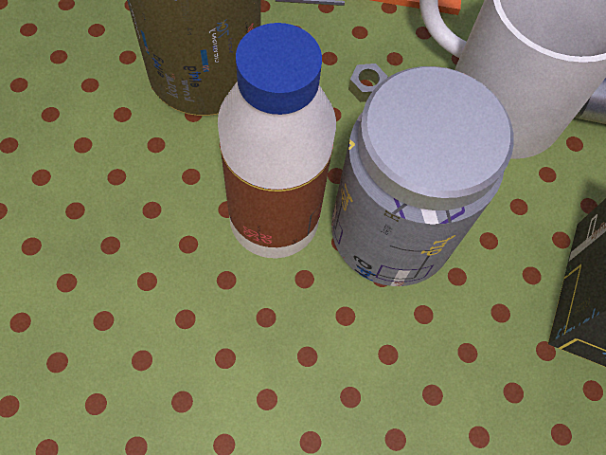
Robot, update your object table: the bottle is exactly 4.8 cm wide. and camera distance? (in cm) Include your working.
True size = 4.8 cm (as stated)
Edge pixels: (220, 140), (333, 140)
Size in pixels = 333 - 220 = 113 px
Focal length ~ 640 px
Distance from the camera = focal length * true size / size in pixels = 640 * 4.8 / 113 = 27.2 cm
